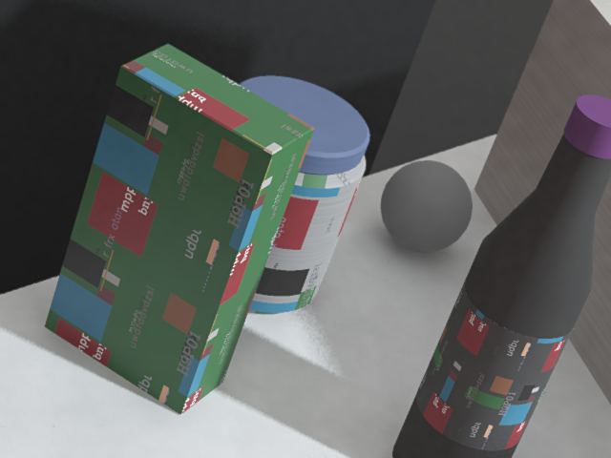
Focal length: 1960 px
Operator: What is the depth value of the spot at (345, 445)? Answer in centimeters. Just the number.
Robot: 104.7
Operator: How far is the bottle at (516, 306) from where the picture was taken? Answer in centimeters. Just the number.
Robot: 96.5
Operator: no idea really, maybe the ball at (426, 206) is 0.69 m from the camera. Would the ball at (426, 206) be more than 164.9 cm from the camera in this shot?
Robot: No.
